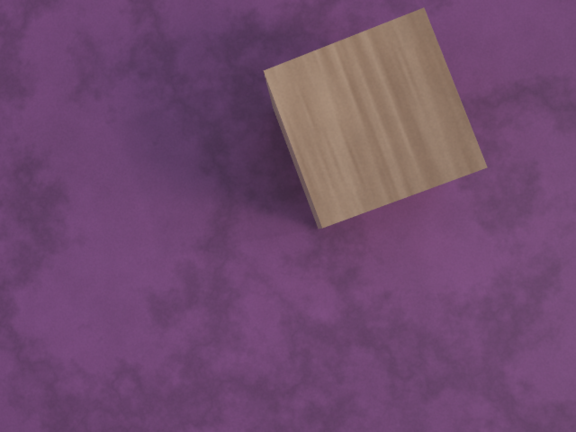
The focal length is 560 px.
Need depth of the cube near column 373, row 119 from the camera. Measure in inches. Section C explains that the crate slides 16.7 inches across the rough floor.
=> 6.2
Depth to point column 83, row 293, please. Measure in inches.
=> 8.1
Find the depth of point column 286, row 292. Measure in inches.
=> 8.1
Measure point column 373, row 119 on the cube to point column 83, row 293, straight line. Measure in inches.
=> 5
